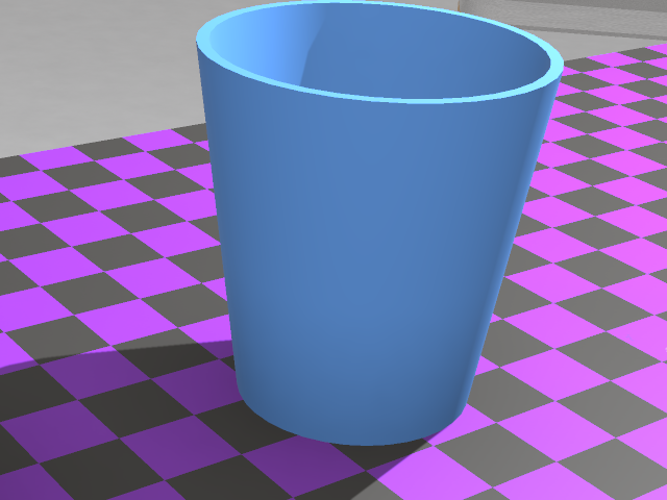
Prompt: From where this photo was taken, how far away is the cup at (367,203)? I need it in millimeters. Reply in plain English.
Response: Measured from the camera, the cup at (367,203) is 304 millimeters away.

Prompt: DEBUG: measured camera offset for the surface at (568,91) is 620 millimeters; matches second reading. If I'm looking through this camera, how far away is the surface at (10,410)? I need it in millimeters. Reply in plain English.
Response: The z-distance from the camera to the surface at (10,410) is 343 millimeters.

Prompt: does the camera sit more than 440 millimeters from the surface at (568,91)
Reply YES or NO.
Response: YES

